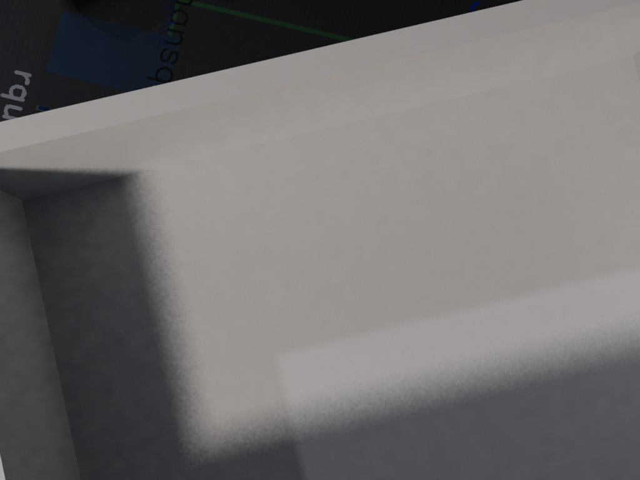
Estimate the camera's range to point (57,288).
~12.1 inches
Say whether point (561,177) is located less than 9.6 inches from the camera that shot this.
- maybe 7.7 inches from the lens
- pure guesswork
no
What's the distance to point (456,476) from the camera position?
~11.9 inches
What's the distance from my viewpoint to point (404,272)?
~12.1 inches
